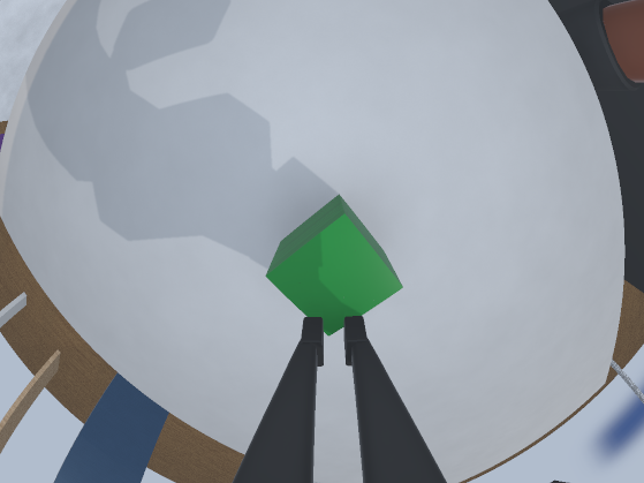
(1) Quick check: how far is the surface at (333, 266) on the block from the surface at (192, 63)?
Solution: 13.6 cm
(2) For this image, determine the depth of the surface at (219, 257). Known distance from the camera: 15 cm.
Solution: 15 cm
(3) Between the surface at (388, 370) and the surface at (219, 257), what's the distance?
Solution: 15 cm
